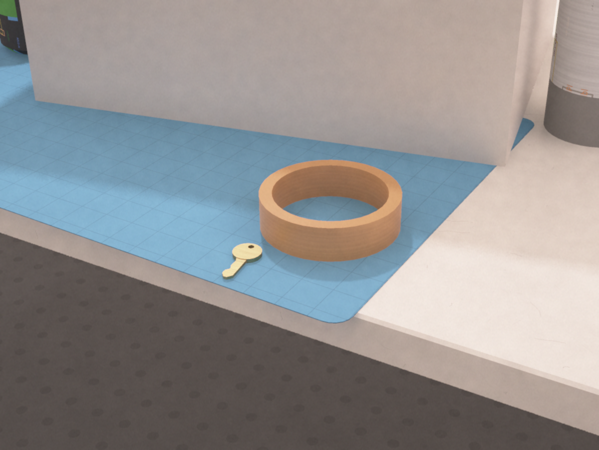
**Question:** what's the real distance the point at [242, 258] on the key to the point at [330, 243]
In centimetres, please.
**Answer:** around 5.5 centimetres

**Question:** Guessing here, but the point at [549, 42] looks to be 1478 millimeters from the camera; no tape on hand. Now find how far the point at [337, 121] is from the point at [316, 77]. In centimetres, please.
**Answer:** around 3.7 centimetres

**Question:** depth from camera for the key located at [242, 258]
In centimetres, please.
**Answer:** around 58.3 centimetres

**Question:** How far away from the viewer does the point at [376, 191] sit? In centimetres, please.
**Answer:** around 63.5 centimetres

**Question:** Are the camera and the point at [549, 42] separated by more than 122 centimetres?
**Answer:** no

